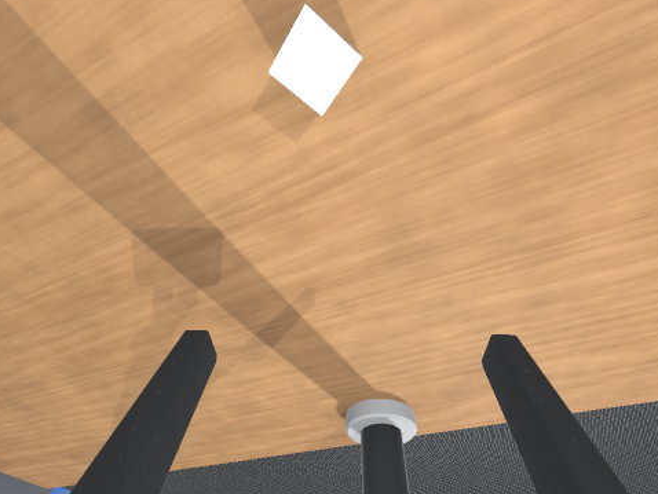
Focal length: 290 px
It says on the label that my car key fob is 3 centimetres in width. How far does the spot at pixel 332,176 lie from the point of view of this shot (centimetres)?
19.8
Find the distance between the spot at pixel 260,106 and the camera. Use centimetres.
17.5
